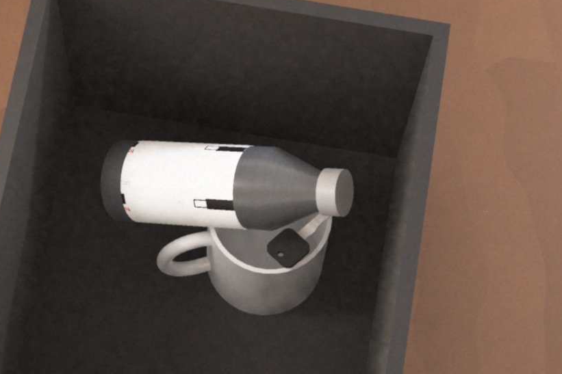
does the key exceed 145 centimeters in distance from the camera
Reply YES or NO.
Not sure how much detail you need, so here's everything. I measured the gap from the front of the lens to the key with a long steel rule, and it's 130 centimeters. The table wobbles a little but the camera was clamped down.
NO

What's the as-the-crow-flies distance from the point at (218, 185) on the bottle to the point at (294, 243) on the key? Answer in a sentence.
I get 8.5 centimeters.

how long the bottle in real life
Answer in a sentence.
It's 18.2 centimeters long.

